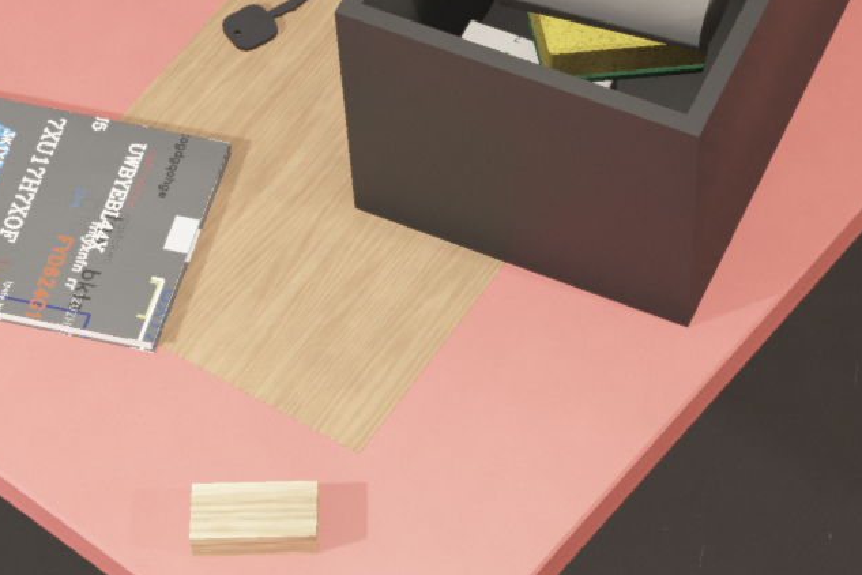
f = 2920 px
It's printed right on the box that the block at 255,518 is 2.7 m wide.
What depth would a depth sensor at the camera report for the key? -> About 1.7 m.
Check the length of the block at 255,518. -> My estimate is 0.07 m.
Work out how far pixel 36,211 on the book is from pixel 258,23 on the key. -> Looks like 0.18 m.
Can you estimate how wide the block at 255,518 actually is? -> I think there's been a mix-up: it looks like 0.04 m, not 2.7 m.
